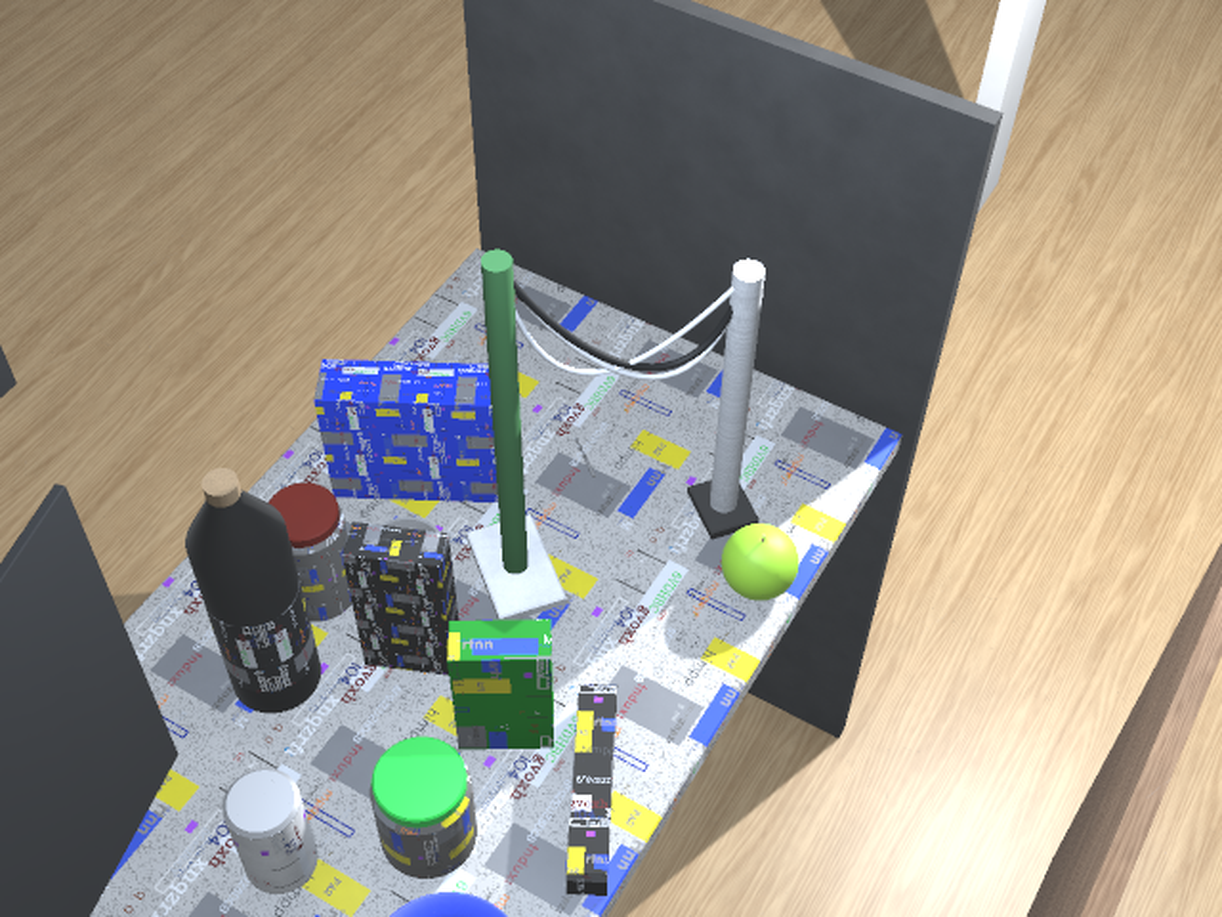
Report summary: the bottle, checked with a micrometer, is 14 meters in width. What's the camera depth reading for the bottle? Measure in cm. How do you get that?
14 meters can't be right, so I'll go by the picture.
Real span ≈ 8.5 cm
Opposite edges: (204, 605), (297, 574)
Apparent span = sqrt((297 - 204)^2 + (605 - 574)^2) = 98 px
Focal length ≈ 1580 px
Distance = focal length * real span / apparent span = 1580 * 8.5 / 98 = 137.0 cm
